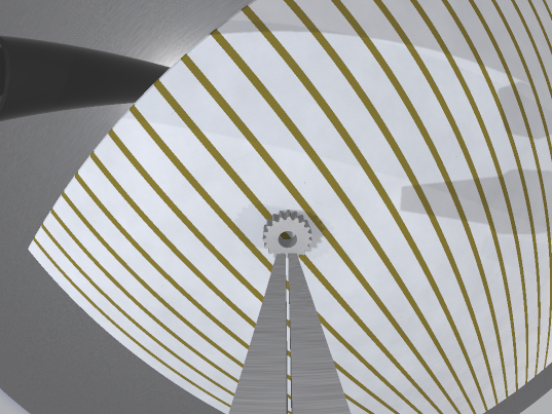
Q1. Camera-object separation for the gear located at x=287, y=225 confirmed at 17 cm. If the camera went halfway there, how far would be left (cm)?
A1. 8.5 cm

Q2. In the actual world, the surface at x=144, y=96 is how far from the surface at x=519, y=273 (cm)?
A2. 35.1 cm

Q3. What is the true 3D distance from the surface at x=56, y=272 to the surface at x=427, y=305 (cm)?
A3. 32.9 cm

